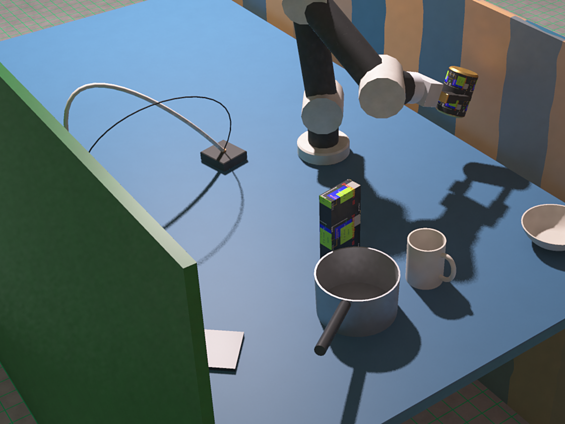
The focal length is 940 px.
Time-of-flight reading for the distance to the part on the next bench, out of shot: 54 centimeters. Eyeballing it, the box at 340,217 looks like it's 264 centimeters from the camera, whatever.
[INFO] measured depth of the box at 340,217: 195 centimeters
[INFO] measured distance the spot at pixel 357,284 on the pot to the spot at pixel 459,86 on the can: 59 centimeters
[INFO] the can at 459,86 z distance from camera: 224 centimeters
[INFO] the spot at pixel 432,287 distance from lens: 196 centimeters
